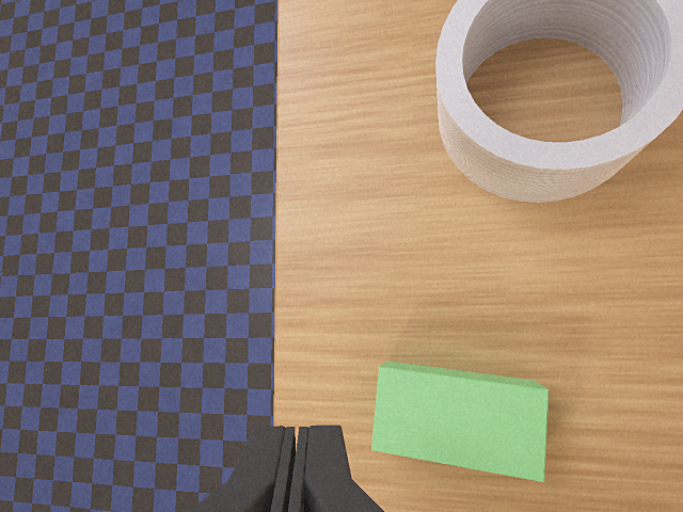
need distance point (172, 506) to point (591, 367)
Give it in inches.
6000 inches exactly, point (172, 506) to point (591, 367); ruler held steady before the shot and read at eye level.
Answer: I think there's been a mix-up: it looks like 44.2 inches, not 6000 inches.
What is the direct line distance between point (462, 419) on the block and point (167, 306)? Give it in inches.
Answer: 41.8 inches
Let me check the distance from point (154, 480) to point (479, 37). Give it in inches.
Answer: 46.6 inches
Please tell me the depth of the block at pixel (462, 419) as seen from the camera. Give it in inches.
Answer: 7.1 inches
